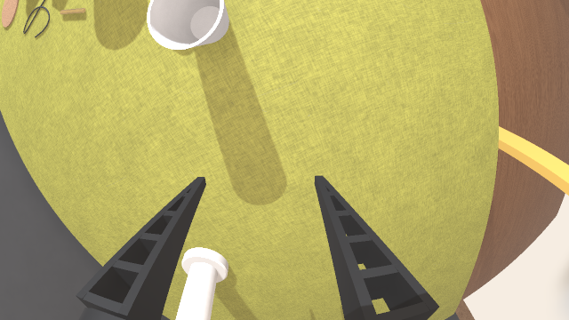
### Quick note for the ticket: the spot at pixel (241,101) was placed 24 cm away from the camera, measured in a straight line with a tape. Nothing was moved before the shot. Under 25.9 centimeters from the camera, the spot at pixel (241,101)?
Yes

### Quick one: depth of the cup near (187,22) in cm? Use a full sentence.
The camera depth at the cup near (187,22) is 18.7 centimeters.

